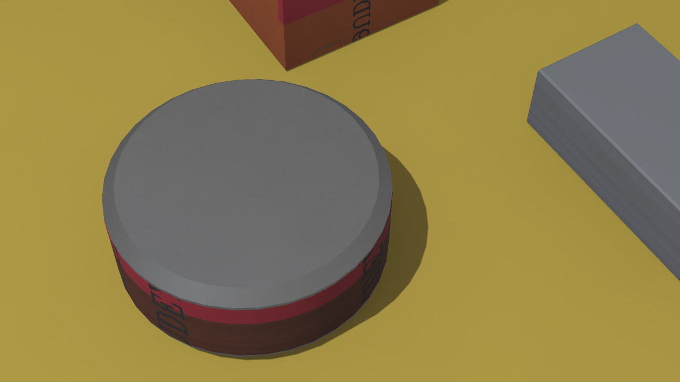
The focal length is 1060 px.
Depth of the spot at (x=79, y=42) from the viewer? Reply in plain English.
Around 39 centimetres.
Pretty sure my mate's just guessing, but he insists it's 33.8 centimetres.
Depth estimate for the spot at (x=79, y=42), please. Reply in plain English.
The camera is 39 centimetres from the spot at (x=79, y=42).
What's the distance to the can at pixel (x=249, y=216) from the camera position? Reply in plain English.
Around 29.9 centimetres.
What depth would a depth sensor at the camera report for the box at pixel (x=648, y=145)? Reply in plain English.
Roughly 32.7 centimetres from the viewpoint.
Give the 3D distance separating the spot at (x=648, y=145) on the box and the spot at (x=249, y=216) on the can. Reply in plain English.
I'd say 12.6 centimetres.
